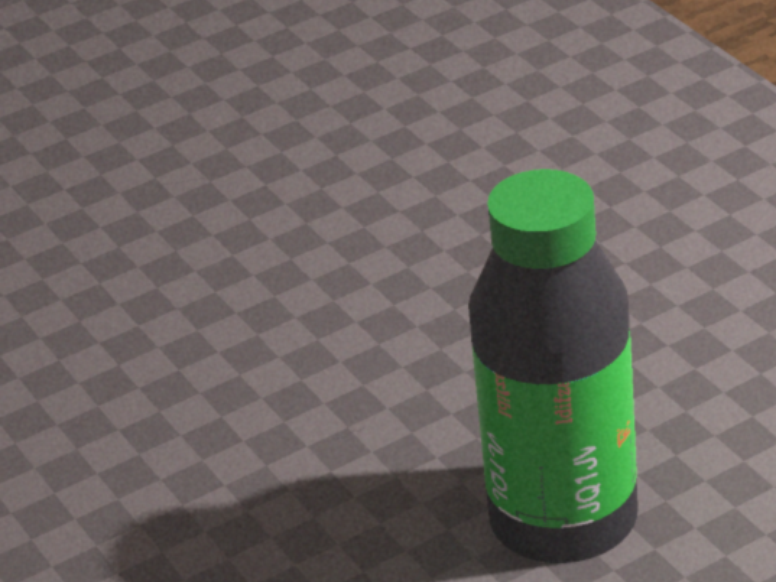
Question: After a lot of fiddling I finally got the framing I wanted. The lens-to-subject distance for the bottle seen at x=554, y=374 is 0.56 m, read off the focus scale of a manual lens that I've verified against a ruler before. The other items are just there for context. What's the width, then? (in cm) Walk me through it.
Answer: Distance from the camera ≈ 56.0 cm, as given
Endpoints: (475, 370), (631, 361)
Apparent span = √((631 - 475)² + (370 - 361)²) = 156 px
Focal length ≈ 2480 px
Actual span = distance from the camera · apparent span / focal length = 56.0 · 156 / 2480 = 3.5 cm
